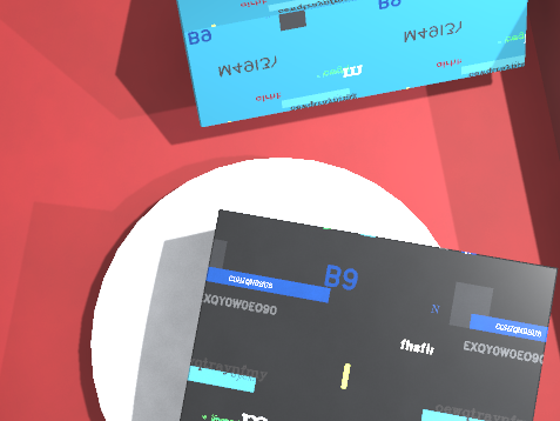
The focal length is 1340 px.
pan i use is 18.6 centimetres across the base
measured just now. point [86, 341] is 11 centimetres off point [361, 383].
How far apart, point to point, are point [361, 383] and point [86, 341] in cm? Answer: 11
